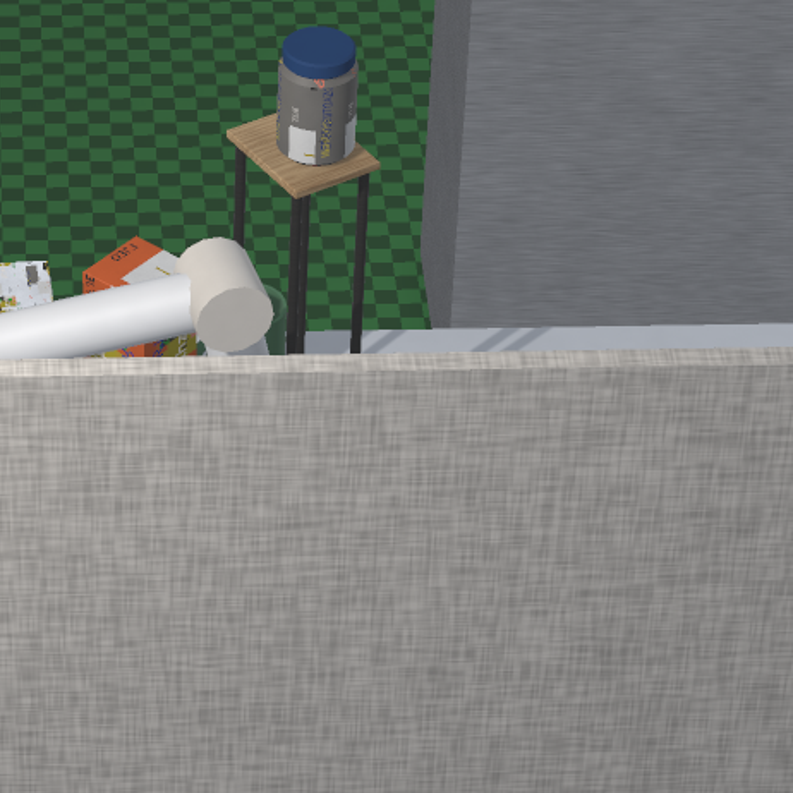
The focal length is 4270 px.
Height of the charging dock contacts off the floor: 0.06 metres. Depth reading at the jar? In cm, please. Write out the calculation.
Actual size ≈ 6.3 cm
Edges: (279, 94), (356, 97)
Apparent size = √((356 − 279)² + (97 − 94)²) = 77 px
Distance from the camera = focal length × actual size ÷ apparent size = 4270 × 6.3 ÷ 77 = 349.4 cm
